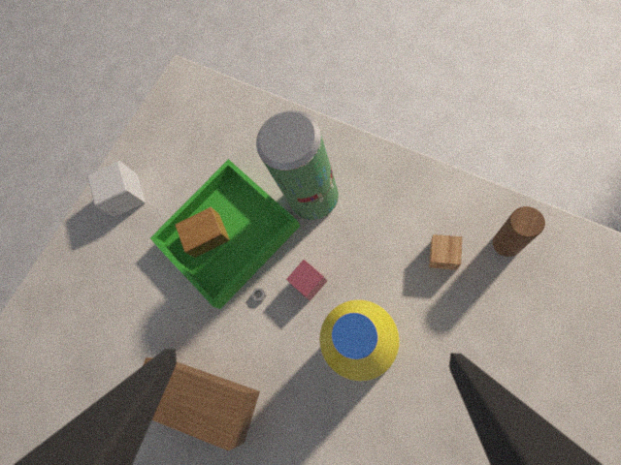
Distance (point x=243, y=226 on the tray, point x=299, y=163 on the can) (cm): 15.6
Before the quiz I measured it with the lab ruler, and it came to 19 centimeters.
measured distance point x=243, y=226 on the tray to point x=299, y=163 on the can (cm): 19
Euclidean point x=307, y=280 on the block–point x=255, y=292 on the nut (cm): 7.5
